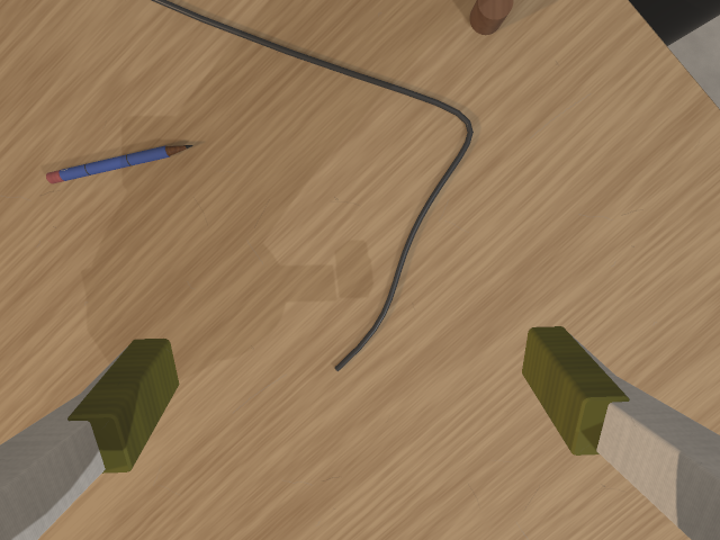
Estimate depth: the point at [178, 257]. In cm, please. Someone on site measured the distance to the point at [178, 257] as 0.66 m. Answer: 66
